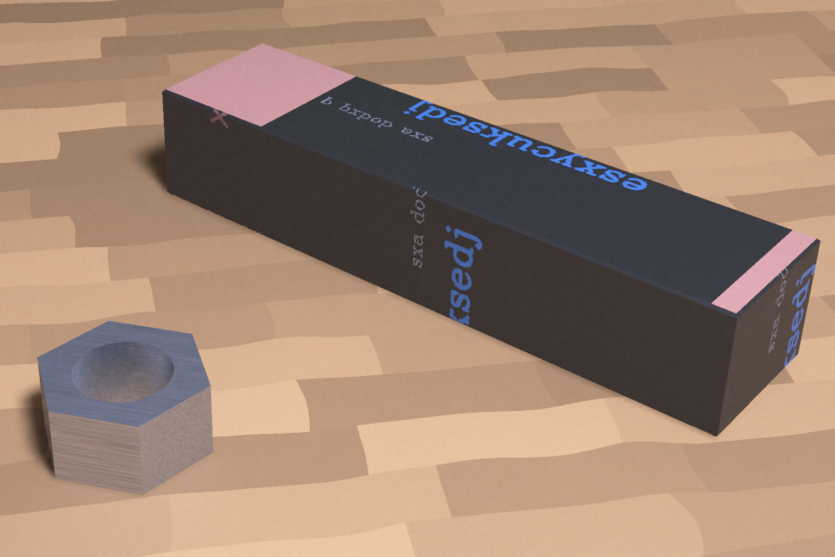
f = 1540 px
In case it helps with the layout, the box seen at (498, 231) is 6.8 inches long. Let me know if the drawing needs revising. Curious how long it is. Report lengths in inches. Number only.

6.8

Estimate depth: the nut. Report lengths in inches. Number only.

12.3

